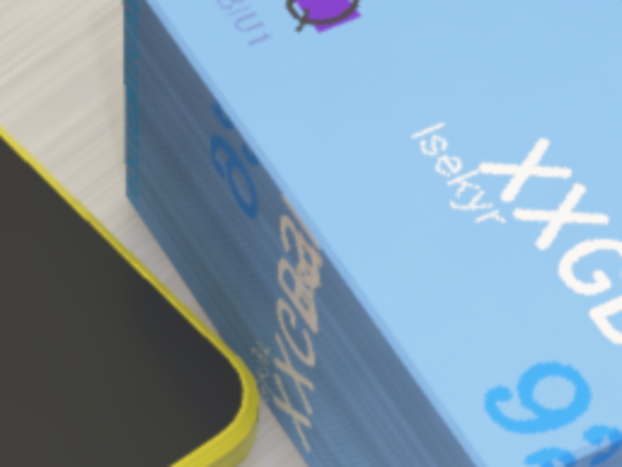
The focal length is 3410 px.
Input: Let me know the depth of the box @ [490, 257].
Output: 401 mm.
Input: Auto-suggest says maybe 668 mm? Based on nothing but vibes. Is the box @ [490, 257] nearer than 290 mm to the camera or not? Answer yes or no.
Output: no
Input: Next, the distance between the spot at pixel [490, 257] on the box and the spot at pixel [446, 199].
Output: Close to 10 mm.
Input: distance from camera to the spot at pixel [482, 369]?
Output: 391 mm, roughly.
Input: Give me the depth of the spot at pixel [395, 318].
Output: I'd estimate 395 mm.
